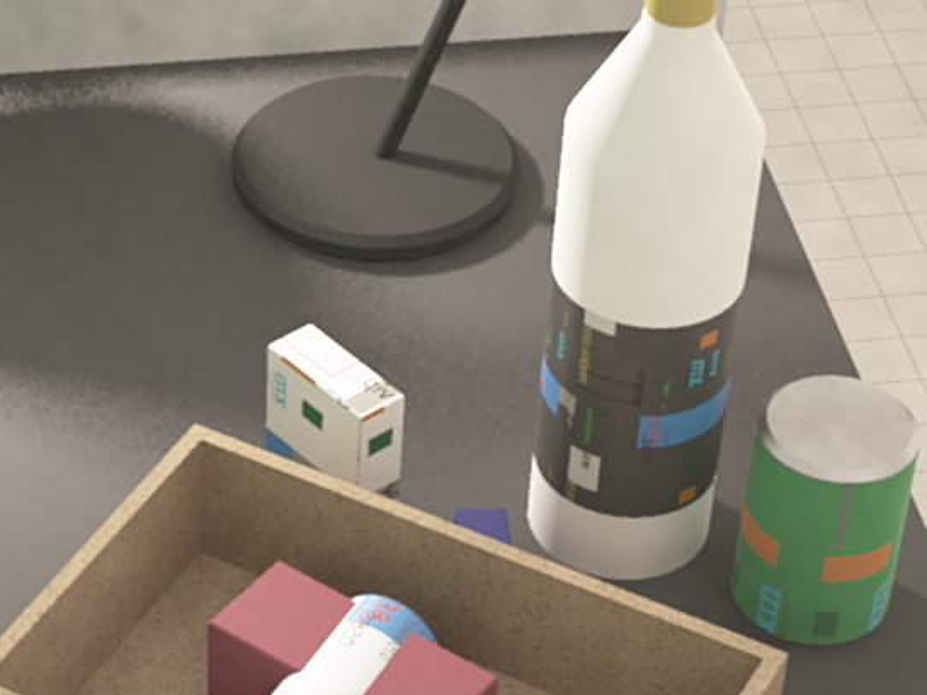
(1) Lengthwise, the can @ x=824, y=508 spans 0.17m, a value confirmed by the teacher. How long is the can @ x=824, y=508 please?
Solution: 0.17m
